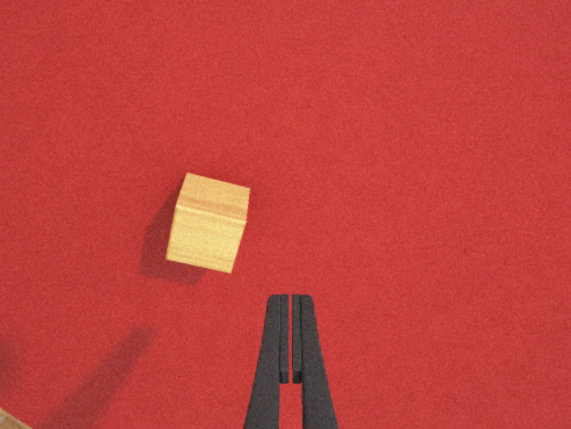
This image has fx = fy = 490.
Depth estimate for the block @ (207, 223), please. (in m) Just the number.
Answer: 0.199
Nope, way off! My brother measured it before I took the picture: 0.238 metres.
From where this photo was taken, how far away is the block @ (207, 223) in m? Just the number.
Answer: 0.238
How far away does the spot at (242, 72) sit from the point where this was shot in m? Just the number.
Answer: 0.232
